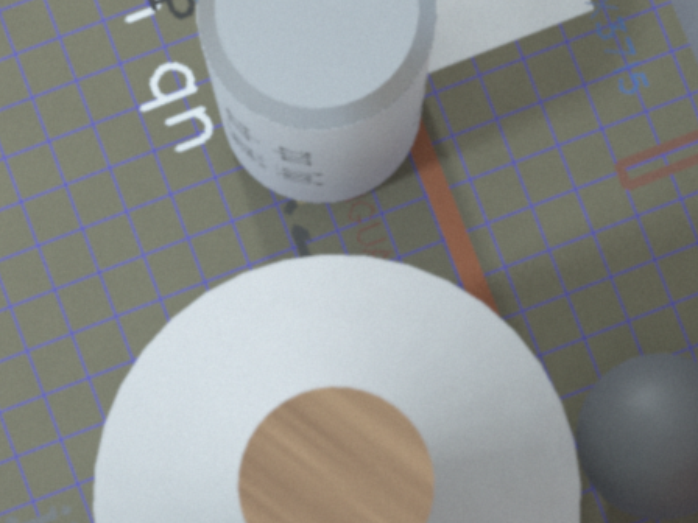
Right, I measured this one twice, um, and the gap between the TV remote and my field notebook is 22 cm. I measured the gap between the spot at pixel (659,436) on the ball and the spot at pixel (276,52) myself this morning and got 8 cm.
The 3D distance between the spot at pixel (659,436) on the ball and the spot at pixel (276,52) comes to 8 cm.
